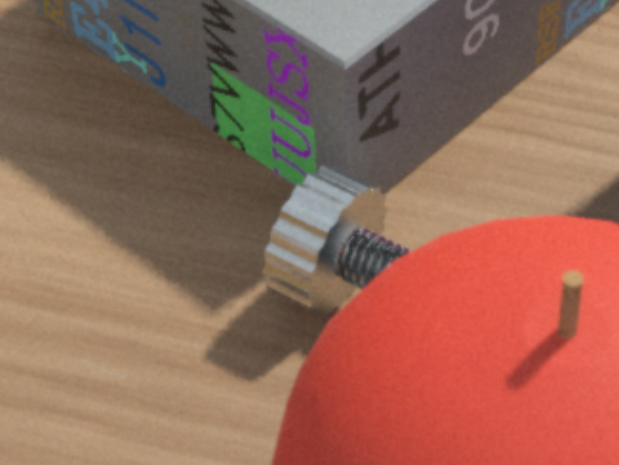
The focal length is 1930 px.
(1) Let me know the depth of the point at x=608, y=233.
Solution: 256 mm
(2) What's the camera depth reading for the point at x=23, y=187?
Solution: 355 mm
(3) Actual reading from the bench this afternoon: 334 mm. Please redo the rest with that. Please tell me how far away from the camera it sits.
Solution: 334 mm
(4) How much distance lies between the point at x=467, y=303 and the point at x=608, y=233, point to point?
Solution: 23 mm
